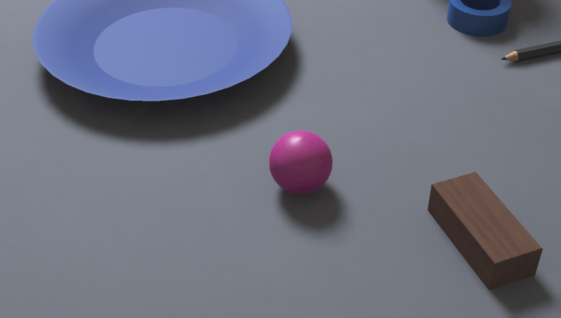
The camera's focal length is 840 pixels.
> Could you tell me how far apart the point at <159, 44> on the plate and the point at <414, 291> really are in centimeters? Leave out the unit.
29.9
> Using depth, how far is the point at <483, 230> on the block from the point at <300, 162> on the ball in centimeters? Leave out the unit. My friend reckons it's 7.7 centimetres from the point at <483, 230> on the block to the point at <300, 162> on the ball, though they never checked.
11.4
